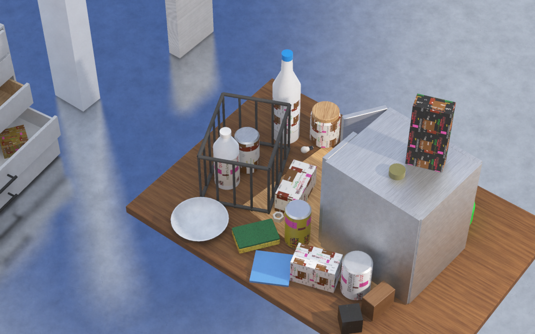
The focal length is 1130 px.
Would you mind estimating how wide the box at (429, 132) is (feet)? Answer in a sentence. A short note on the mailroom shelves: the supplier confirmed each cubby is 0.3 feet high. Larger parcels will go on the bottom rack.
The span of the box at (429, 132) from edge to edge is 0.3 feet.

